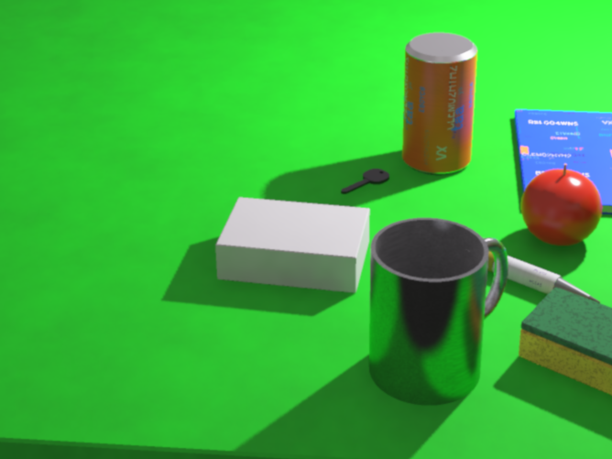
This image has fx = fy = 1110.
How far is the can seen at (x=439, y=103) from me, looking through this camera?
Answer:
about 101.6 cm
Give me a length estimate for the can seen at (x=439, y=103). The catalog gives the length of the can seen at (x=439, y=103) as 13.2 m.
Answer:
Roughly 13.2 cm. The 13.2 m figure must have the wrong number or unit.
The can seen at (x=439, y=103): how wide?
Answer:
about 6.3 cm
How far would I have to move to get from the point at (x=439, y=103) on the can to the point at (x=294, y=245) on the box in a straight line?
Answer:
about 21.8 cm
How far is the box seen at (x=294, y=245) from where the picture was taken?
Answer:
about 88.6 cm
